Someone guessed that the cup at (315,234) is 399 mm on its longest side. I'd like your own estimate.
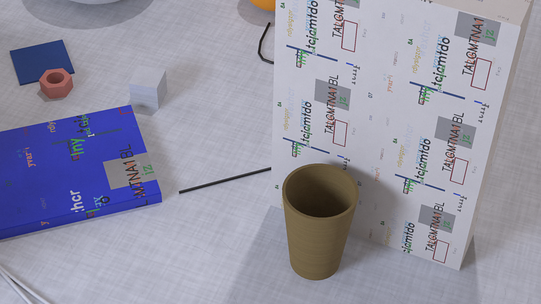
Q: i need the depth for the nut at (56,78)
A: 1120 mm
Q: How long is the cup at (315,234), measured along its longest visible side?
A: 114 mm
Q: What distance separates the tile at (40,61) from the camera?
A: 1149 mm
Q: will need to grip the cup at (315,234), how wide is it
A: 63 mm
